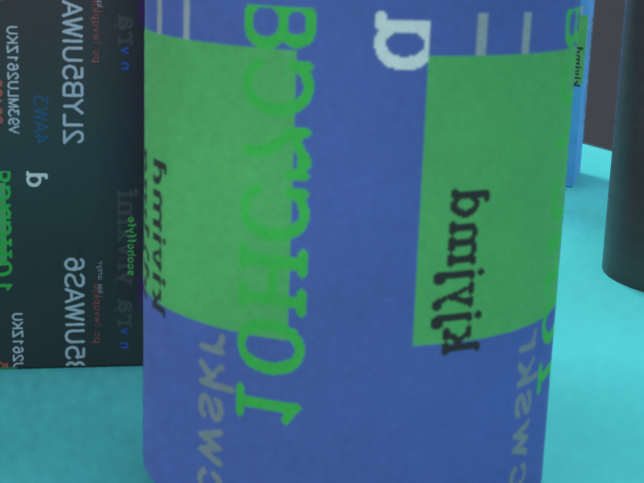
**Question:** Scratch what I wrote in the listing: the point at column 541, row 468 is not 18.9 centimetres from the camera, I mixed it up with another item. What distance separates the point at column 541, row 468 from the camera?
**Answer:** I'd estimate 23.8 centimetres.

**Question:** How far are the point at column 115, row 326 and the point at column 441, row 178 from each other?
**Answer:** Just about 12.6 centimetres.

